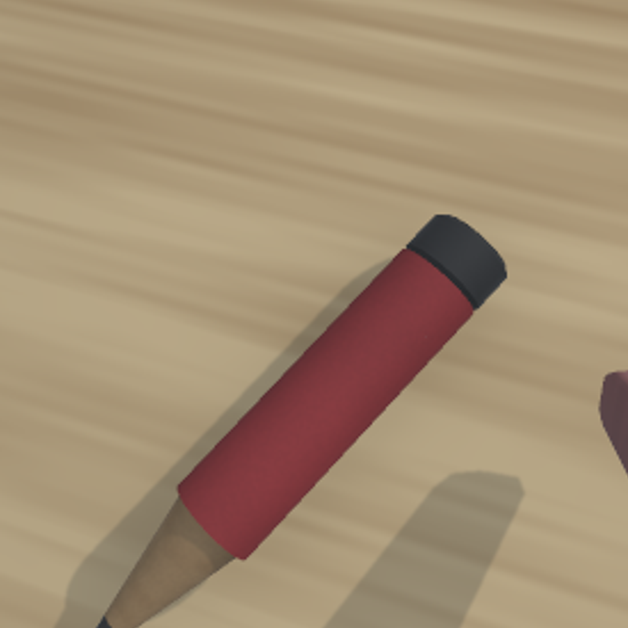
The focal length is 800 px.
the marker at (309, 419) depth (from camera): 12.3 cm
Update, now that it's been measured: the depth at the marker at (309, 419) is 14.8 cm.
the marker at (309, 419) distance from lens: 14.8 cm
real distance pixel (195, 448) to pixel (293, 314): 3.4 cm
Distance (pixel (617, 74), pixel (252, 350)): 9.9 cm
